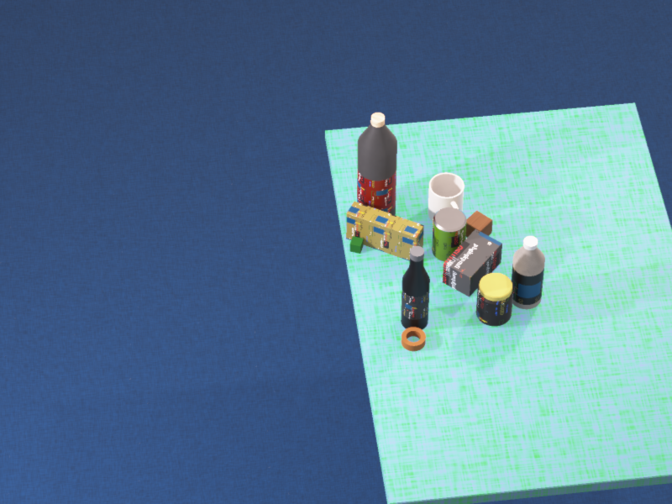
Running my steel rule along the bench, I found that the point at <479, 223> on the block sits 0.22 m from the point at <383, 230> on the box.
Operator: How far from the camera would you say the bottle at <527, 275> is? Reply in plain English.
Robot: Measured from the camera, the bottle at <527, 275> is 5.28 m away.
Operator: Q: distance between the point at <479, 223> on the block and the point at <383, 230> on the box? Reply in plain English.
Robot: Straight-line distance, the point at <479, 223> on the block to the point at <383, 230> on the box: 0.22 m.
